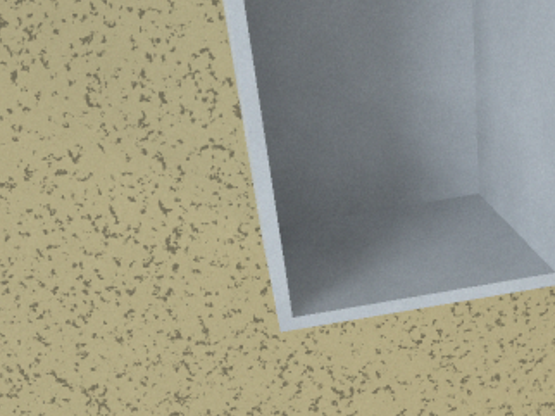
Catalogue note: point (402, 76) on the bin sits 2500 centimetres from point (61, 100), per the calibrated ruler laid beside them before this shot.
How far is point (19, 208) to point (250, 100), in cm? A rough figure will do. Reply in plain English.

Somewhere around 13 centimetres.

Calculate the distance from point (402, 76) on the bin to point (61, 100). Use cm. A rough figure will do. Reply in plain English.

About 13 centimetres, going by the photo. Is 2500 centimetres a typo?

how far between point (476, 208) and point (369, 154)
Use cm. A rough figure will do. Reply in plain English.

Approximately 5 centimetres.

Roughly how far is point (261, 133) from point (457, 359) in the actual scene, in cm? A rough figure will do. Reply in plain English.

That's roughly 17 centimetres.

